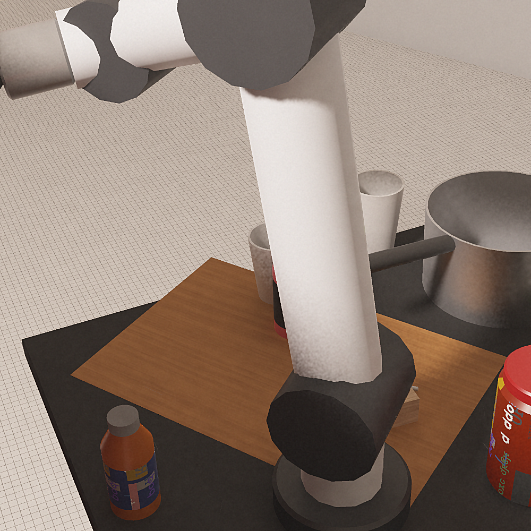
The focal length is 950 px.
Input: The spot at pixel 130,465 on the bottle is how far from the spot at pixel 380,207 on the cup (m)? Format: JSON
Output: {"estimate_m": 0.516}
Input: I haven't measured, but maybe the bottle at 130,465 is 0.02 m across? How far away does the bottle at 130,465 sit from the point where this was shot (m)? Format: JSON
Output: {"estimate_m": 0.902}
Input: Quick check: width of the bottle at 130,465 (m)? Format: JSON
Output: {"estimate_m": 0.05}
